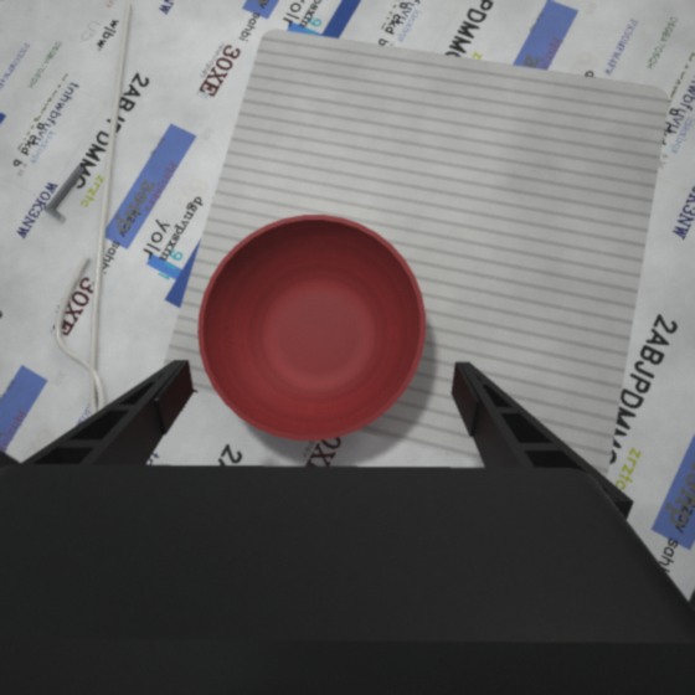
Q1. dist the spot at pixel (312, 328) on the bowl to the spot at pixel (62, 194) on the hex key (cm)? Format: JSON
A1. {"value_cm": 20.4}

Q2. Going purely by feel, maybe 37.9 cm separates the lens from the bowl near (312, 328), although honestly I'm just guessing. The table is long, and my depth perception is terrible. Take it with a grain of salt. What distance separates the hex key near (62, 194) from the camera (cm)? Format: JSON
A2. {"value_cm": 29.3}

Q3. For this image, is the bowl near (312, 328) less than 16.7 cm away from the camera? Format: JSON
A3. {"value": false}

